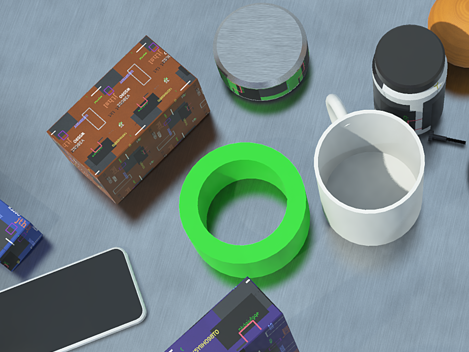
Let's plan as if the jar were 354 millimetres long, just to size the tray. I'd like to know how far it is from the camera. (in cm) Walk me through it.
Physical span ≈ 8.5 cm
Edge pixels: (404, 121), (413, 24)
Span in the image = √((413 − 404)² + (121 − 24)²) = 97 px
Focal length ≈ 1140 px
Depth = focal length × physical span ÷ span in the image = 1140 × 8.5 ÷ 97 = 99.9 cm
